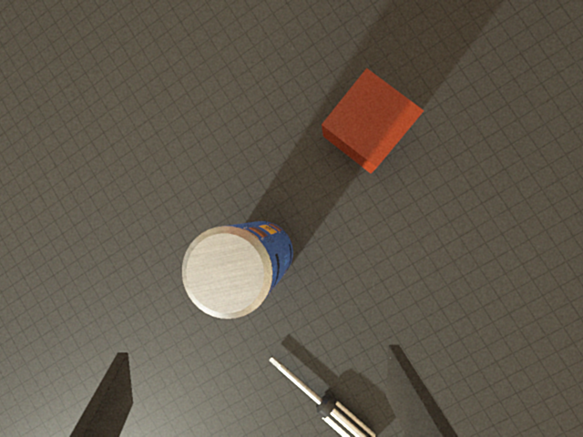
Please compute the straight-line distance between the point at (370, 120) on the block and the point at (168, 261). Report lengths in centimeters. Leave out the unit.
21
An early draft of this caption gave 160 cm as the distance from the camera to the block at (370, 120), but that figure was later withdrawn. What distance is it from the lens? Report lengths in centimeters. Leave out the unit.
31.6
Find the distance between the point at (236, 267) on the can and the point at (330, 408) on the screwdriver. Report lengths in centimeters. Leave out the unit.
18.1
